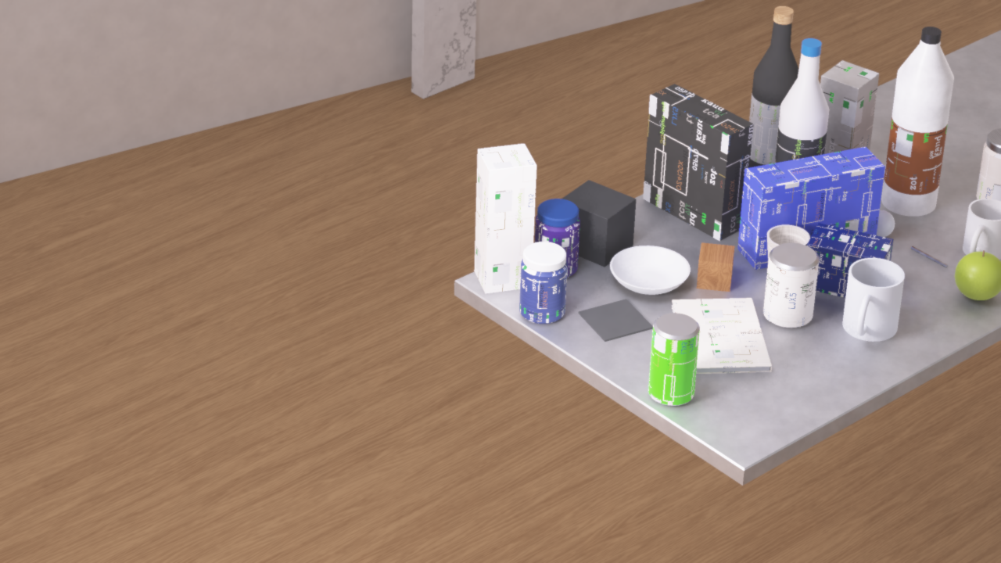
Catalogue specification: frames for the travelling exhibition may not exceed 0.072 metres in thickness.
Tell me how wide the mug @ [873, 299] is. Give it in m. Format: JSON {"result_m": 0.08}
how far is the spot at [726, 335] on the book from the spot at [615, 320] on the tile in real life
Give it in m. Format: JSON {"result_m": 0.17}
